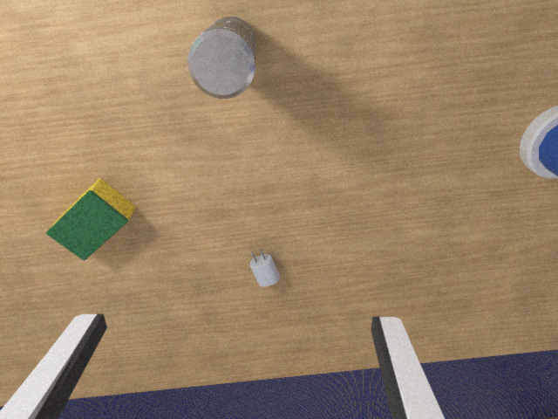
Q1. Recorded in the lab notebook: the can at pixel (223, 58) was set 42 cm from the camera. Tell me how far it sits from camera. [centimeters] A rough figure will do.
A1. 42 cm

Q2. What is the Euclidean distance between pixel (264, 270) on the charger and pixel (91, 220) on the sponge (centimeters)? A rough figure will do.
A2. 30 cm

